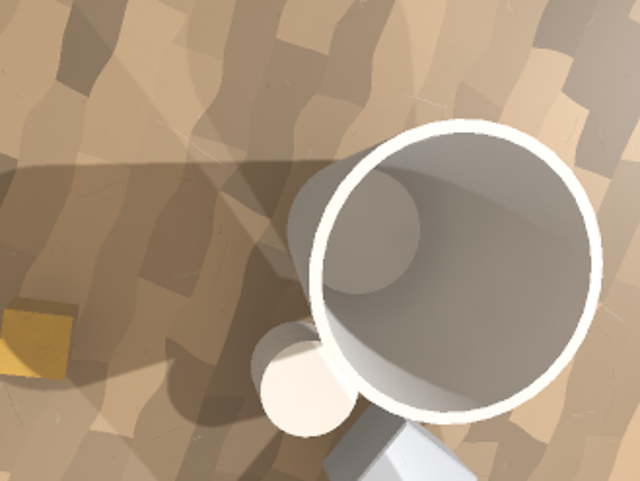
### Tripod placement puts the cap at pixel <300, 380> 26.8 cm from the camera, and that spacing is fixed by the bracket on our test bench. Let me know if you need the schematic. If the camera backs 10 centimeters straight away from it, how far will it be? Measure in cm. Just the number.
36.8

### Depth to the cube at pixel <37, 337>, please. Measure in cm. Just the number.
26

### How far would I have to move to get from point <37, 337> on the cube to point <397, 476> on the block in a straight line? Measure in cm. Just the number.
12.7

